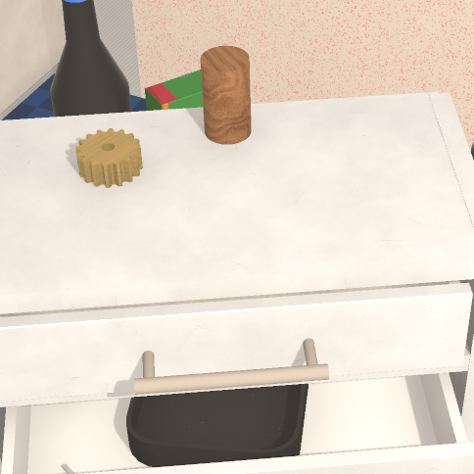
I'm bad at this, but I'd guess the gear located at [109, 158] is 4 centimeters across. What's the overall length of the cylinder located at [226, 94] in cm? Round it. approximately 7 centimeters
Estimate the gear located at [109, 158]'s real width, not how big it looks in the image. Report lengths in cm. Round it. approximately 5 centimeters
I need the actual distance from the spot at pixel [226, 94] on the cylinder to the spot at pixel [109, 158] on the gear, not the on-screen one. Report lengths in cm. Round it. approximately 10 centimeters
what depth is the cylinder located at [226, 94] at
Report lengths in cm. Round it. approximately 90 centimeters
